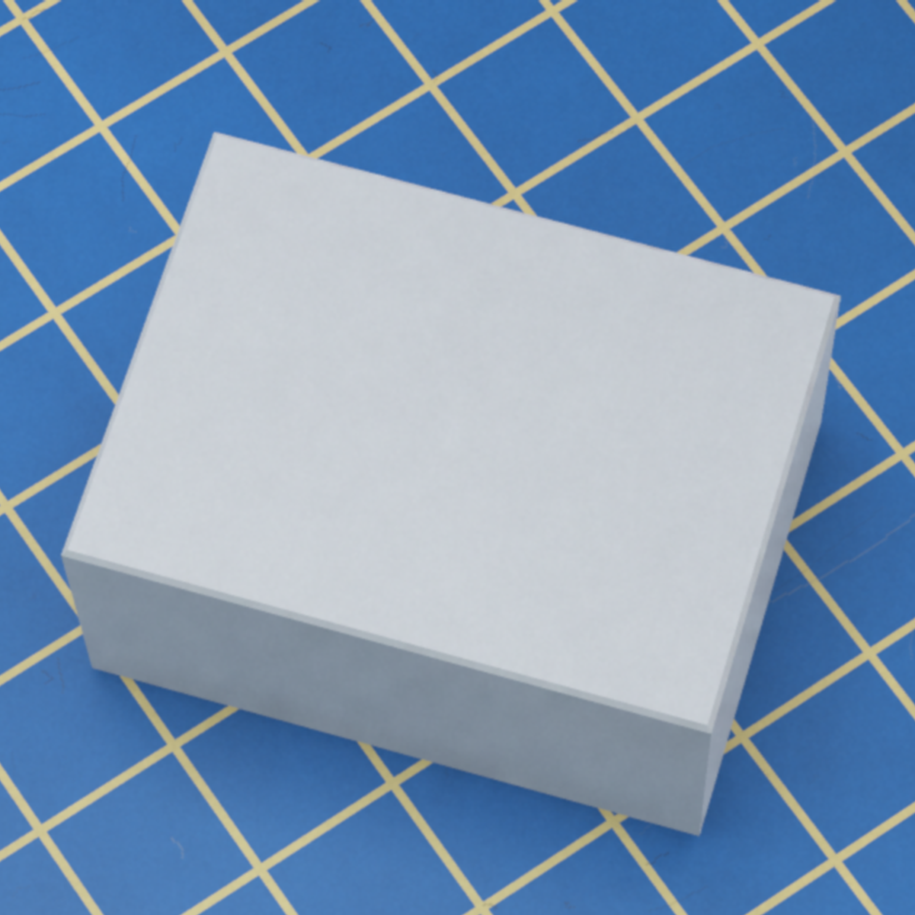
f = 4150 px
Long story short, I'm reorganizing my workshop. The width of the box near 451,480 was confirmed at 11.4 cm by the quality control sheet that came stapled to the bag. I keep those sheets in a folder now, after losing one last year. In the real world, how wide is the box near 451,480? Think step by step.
True span ≈ 11.4 cm (your figure)
There's nothing to calculate: the width is 11.4 cm.
